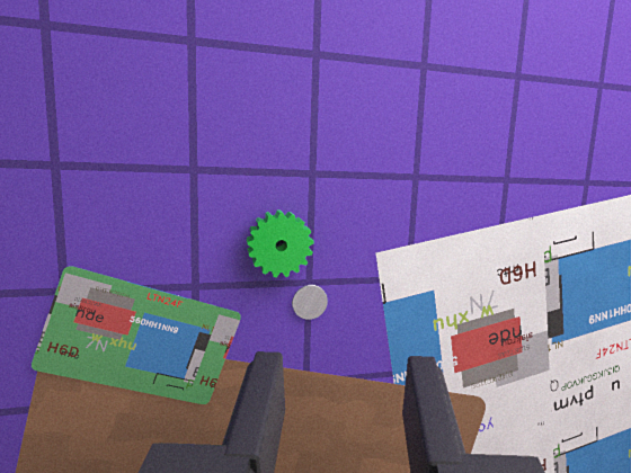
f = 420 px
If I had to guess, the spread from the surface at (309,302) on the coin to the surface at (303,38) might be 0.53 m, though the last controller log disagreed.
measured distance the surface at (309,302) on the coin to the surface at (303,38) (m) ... 0.136
